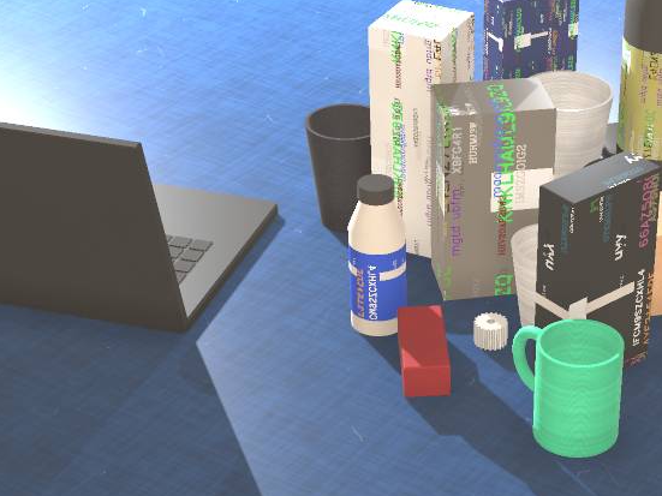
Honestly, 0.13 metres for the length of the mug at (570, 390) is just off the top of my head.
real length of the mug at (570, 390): 0.1 metres.
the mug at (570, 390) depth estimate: 1.29 metres.
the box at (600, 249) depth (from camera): 1.33 metres.
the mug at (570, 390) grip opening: 0.07 metres.
